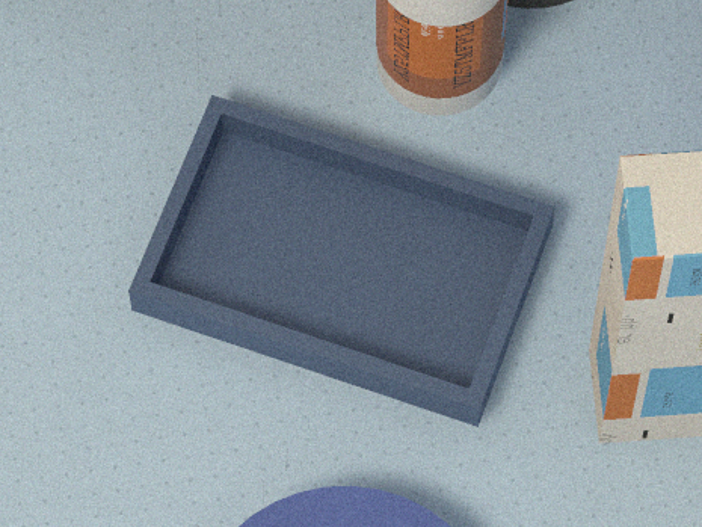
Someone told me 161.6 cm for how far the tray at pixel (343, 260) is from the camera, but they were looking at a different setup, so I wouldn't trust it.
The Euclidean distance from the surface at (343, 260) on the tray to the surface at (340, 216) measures 1.8 cm.
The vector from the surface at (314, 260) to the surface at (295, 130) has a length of 4.9 cm.
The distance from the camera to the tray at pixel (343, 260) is 119.8 cm.
